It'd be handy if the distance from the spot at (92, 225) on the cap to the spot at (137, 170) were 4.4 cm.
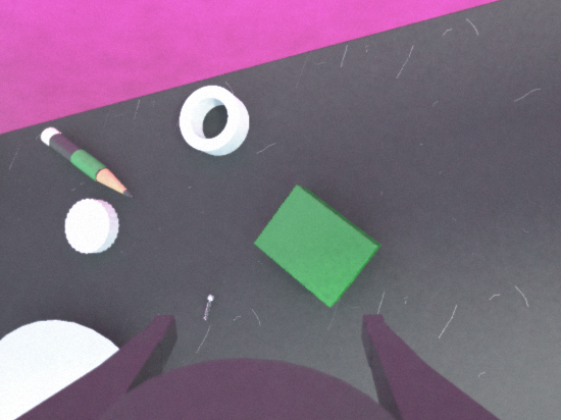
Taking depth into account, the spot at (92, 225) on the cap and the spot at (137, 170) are 5.9 cm apart.
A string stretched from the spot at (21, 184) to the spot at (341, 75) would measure 30.8 cm.
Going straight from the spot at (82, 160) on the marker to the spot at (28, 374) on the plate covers 19.2 cm.
